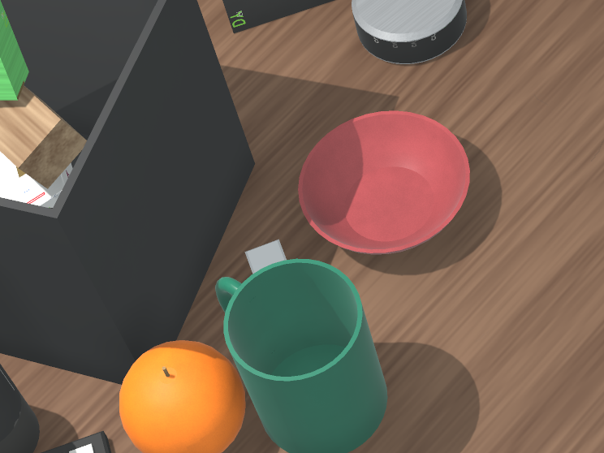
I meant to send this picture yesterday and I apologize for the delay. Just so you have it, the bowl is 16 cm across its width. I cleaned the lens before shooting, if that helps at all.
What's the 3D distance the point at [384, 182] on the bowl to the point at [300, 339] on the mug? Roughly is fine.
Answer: approx. 19 cm
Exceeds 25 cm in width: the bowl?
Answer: no
